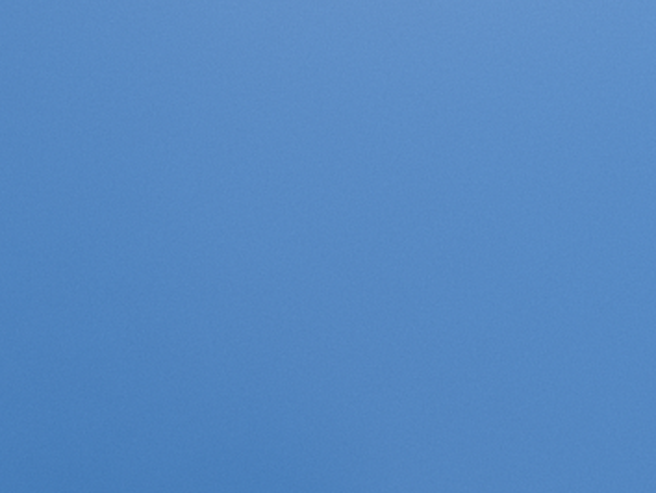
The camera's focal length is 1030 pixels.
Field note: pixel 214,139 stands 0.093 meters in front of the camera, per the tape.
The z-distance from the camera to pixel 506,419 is 0.107 meters.
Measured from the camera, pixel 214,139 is 0.093 meters away.
